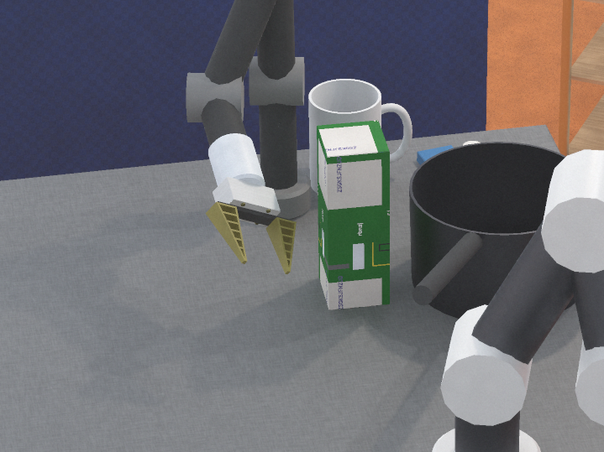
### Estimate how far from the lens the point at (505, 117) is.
17.7 ft.

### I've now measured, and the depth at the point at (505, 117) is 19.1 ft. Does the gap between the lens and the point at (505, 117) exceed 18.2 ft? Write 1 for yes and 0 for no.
1

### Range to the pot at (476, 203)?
12.4 ft.

